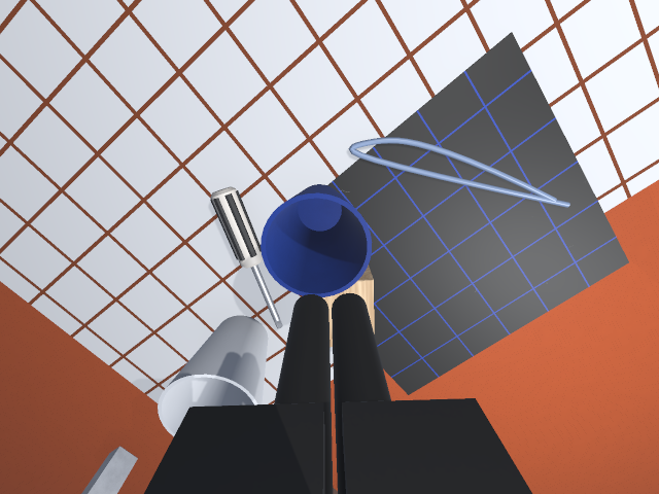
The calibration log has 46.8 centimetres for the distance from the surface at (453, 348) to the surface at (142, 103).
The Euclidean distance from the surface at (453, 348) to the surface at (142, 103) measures 46.8 centimetres.
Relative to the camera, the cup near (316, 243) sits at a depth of 30.8 centimetres.
